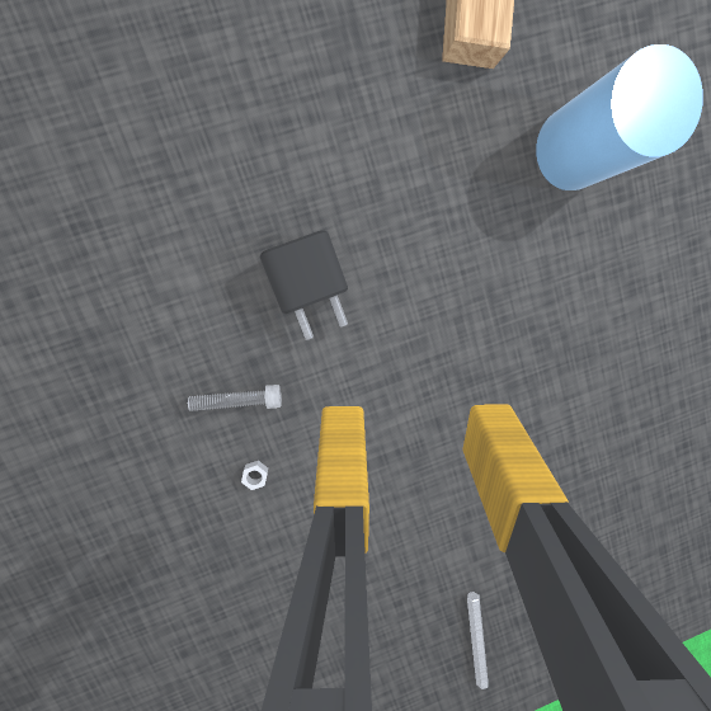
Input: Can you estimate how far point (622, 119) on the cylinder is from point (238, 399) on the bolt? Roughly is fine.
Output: 9 in
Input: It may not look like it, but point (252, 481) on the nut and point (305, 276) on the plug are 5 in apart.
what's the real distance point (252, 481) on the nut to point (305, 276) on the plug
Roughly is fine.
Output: 5 in
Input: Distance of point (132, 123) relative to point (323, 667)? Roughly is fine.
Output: 14 in
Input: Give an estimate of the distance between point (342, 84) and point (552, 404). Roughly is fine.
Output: 9 in
